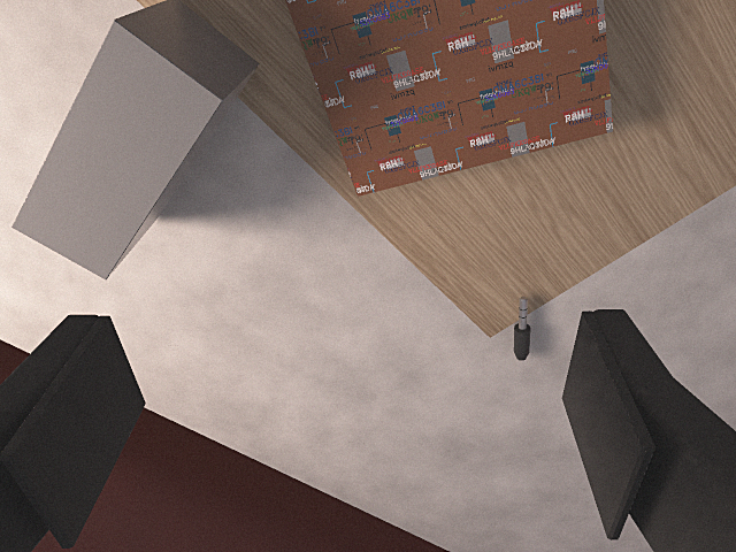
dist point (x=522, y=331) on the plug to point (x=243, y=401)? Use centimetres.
26.1 cm
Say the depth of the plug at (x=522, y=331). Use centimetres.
42 cm
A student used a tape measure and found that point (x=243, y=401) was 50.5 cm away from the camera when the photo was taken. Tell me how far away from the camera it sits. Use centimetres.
50.5 cm
